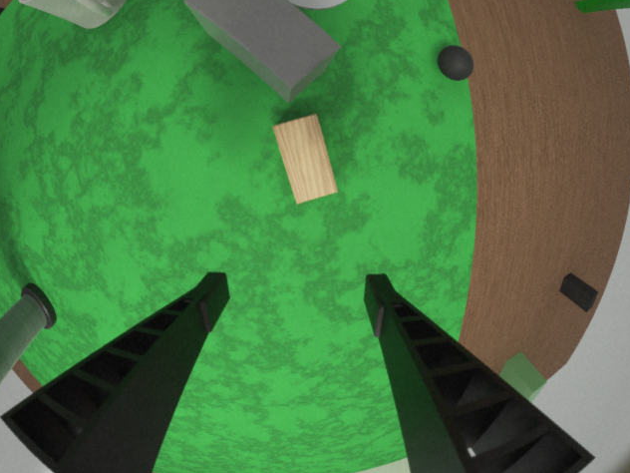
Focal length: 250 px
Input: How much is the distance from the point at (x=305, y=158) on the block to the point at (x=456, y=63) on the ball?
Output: Looks like 0.179 m.
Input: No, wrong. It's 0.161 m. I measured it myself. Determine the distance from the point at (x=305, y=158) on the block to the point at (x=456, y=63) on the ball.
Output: The stated value is 0.161 m.
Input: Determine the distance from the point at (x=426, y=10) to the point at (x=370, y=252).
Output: It comes to 0.264 m.
